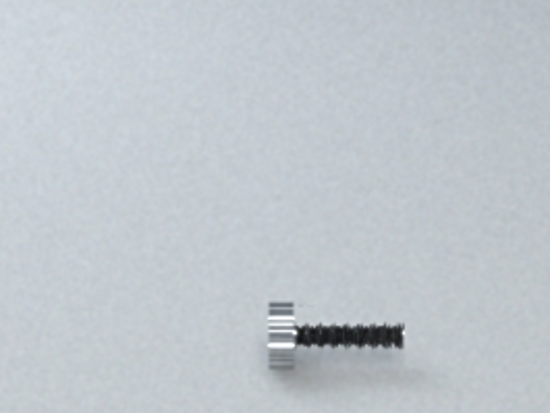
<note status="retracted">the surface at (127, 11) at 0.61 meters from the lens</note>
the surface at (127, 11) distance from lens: 0.58 meters
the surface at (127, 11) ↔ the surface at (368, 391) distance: 0.31 meters
